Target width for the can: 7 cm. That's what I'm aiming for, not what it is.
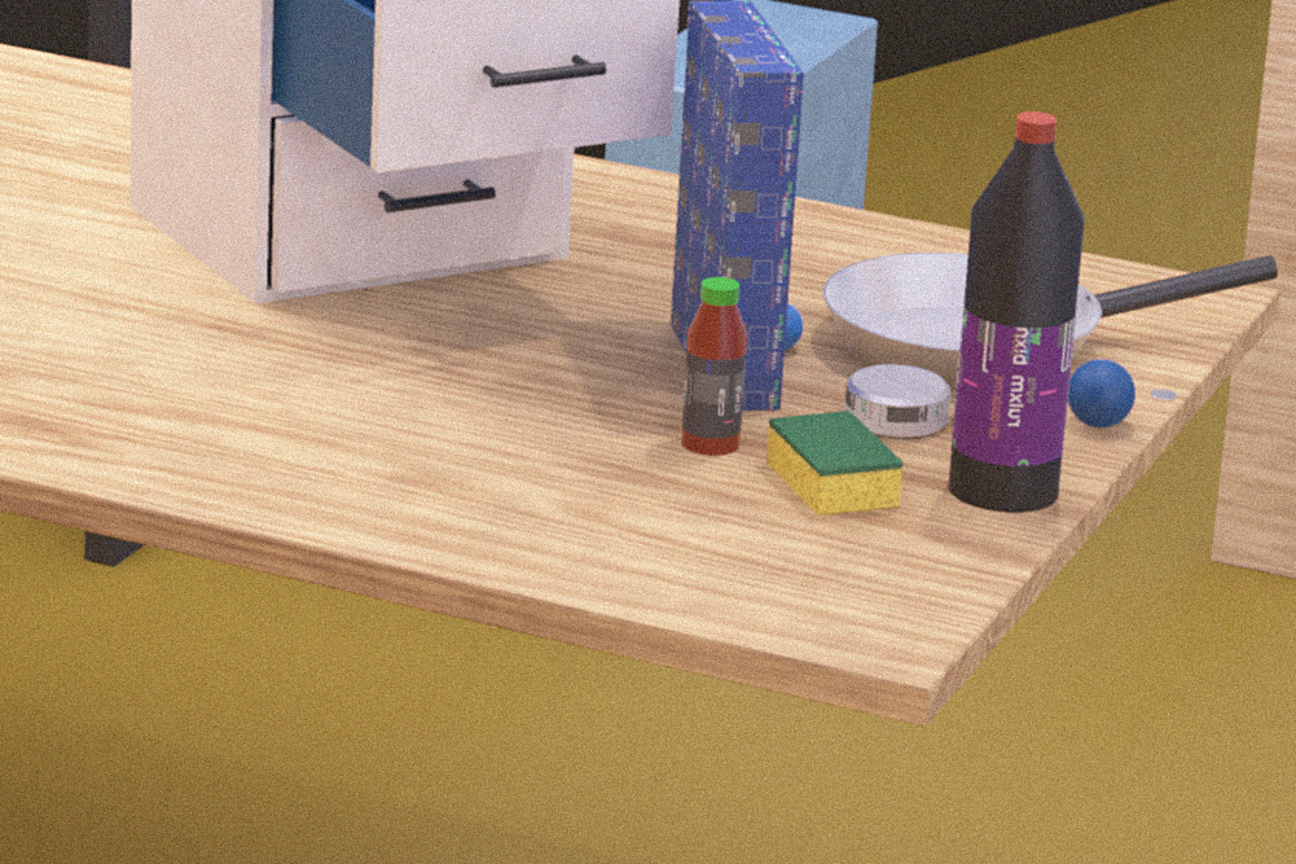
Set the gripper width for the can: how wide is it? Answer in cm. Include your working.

Depth ≈ 342.4 cm
Edge pixels: (846, 402), (948, 402)
Size in the image = 948 − 846 = 102 px
Focal length ≈ 4210 px
Physical size = depth × size in the image ÷ focal length = 342.4 × 102 ÷ 4210 = 8.3 cm
